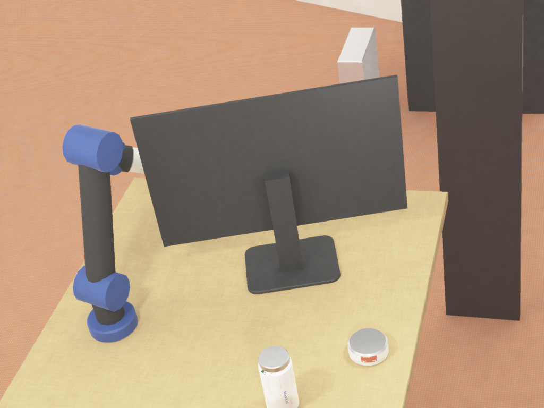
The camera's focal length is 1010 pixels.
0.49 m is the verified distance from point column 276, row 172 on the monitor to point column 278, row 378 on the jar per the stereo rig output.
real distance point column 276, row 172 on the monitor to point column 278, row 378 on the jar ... 0.49 m
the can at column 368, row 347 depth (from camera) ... 2.13 m
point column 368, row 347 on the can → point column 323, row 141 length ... 0.45 m
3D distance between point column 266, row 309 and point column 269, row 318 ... 0.03 m
